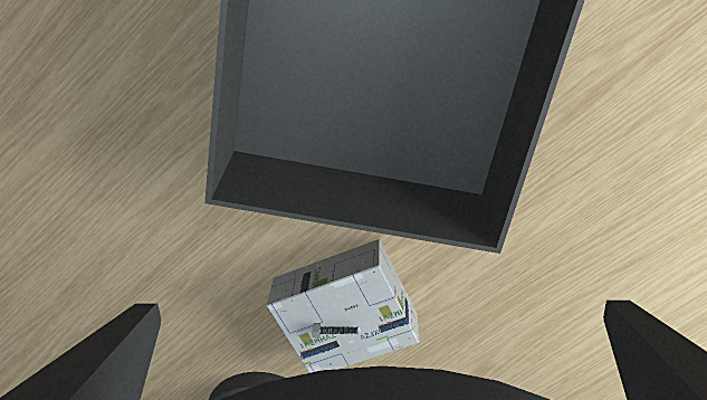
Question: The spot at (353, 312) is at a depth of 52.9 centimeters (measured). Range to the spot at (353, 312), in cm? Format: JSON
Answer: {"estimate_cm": 52.9}

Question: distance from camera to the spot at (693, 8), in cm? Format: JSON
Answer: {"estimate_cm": 44.8}

